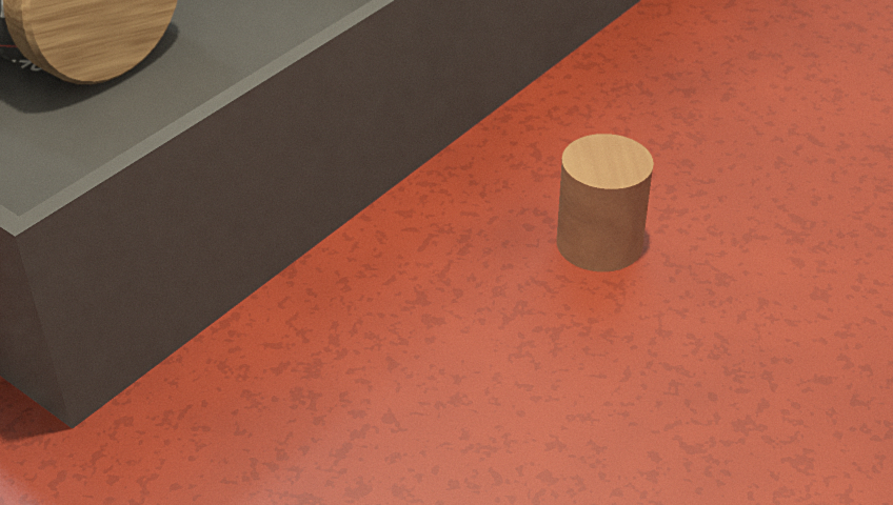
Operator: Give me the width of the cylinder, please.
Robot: 2.8 centimetres
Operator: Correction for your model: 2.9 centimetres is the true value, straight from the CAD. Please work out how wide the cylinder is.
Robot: 2.9 centimetres
